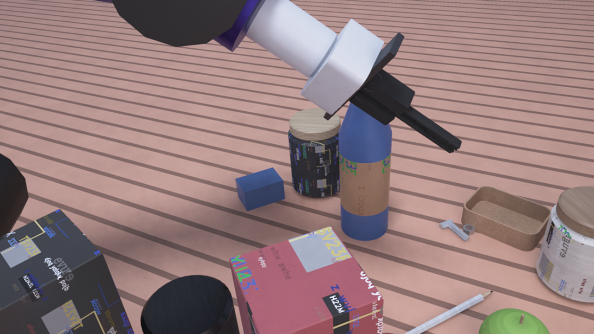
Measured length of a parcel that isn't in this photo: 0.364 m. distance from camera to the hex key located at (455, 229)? About 0.59 m.
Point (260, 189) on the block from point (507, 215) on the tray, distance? About 0.323 m.
